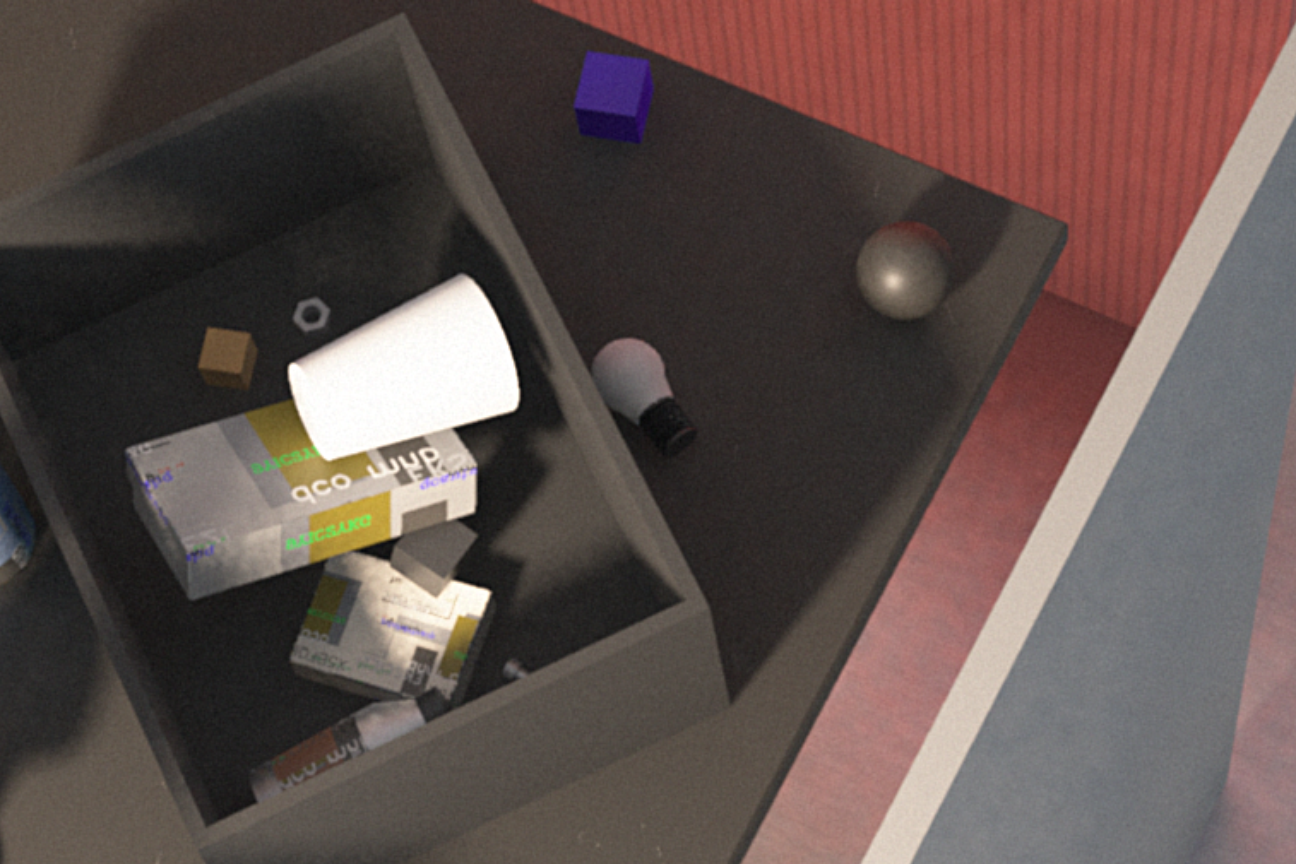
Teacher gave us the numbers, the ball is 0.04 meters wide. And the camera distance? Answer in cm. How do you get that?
True span ~ 4.0 cm (your figure)
Endpoints: (871, 304), (939, 236)
Span in pixels = sqrt((939 - 871)**2 + (304 - 236)**2) = 96 px
Focal length ~ 4040 px
Depth = focal length * true span / span in pixels = 4040 * 4.0 / 96 = 168.3 cm
